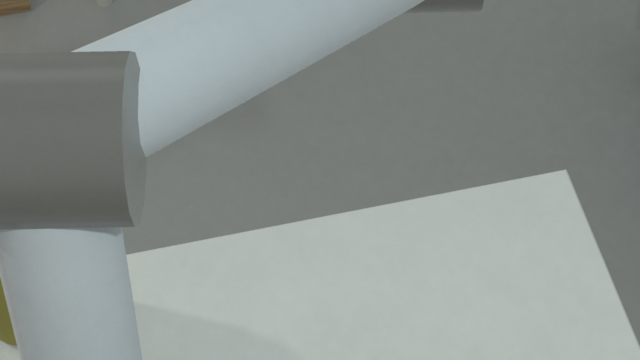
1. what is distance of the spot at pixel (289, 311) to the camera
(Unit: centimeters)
around 112.6 cm
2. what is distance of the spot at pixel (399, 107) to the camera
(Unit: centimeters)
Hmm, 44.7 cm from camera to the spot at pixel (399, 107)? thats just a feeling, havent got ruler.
around 221.9 cm
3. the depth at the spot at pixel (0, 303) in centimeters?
around 104.7 cm
